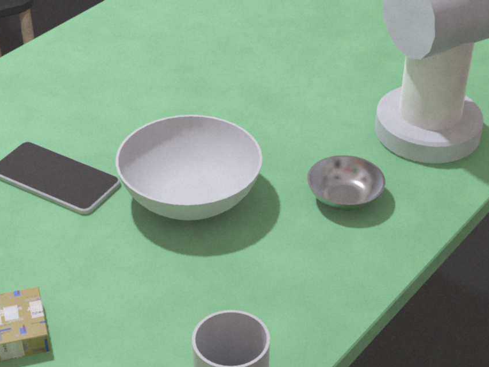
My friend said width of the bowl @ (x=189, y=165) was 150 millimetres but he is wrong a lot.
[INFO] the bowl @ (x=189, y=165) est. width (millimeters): 174
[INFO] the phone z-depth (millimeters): 1257
